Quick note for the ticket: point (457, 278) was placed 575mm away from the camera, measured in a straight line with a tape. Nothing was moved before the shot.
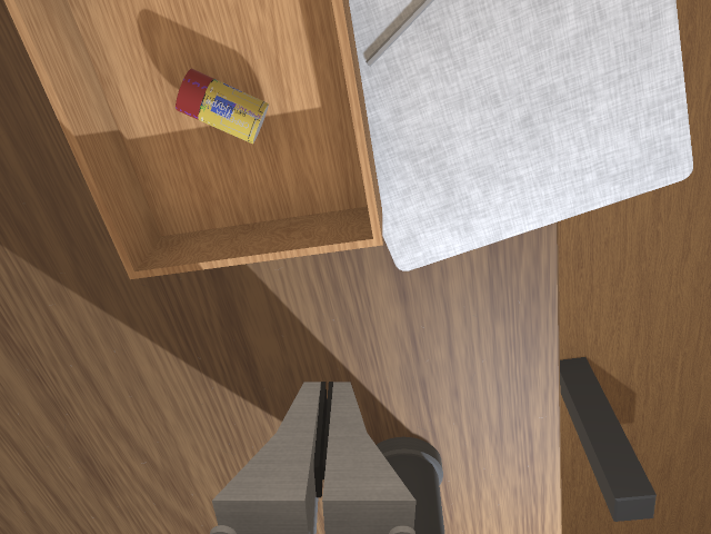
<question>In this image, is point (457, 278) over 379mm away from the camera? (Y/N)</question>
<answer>Y</answer>
